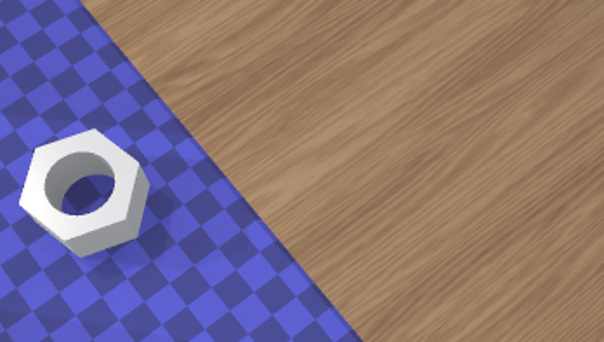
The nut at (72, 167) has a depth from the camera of 240mm.
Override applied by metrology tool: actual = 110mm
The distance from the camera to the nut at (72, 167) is 110mm.
